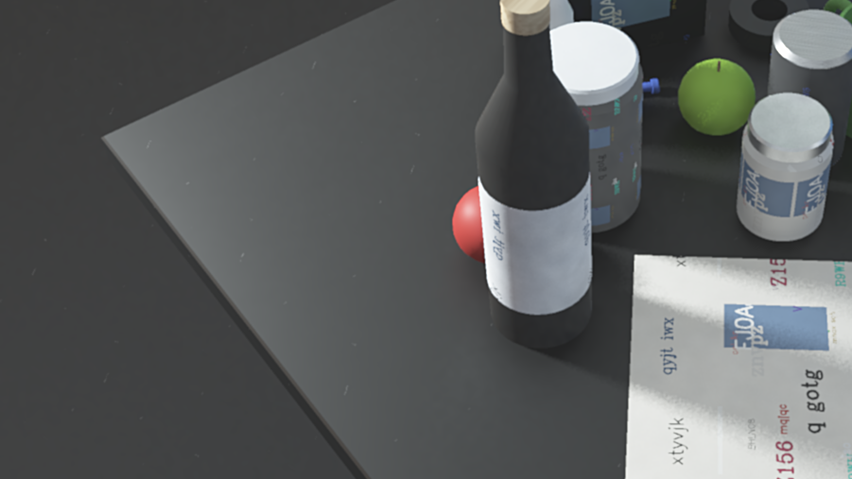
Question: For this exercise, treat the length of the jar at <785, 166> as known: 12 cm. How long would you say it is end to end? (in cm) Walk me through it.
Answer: True size = 12.0 cm (from the question)
Answer: 12.0 cm
